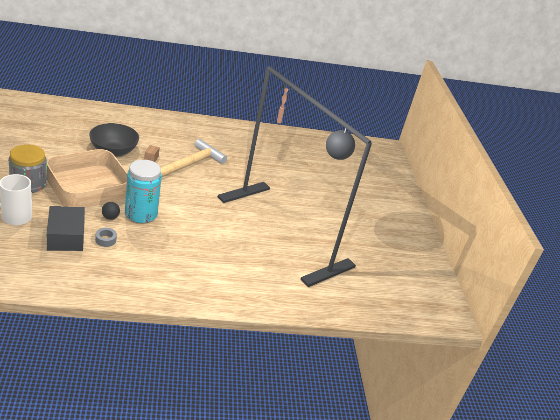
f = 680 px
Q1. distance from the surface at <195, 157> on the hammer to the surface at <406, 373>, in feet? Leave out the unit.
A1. 3

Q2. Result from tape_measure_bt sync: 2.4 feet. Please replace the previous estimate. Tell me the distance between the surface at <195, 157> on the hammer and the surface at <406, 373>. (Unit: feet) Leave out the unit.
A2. 2.4

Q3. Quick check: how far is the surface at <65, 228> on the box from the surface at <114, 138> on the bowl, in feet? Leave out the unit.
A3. 1.3

